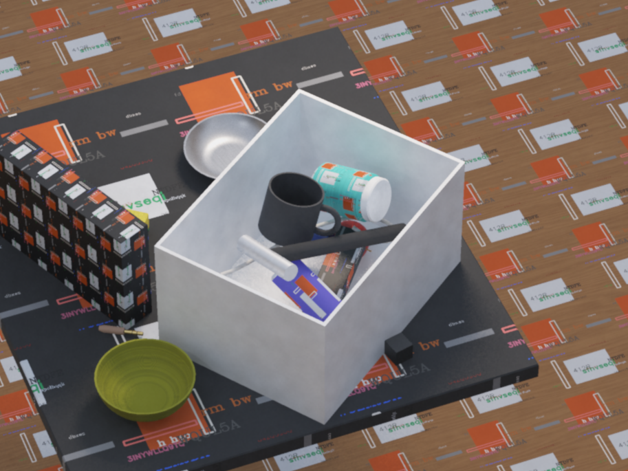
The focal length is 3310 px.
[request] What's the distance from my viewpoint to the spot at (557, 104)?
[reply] 6.7 meters
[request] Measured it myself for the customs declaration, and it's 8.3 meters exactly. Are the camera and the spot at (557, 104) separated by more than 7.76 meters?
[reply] yes
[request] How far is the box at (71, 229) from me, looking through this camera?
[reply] 6.25 meters
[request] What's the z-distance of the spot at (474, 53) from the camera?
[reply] 8.43 meters
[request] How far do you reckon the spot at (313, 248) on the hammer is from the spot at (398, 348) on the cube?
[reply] 0.26 meters
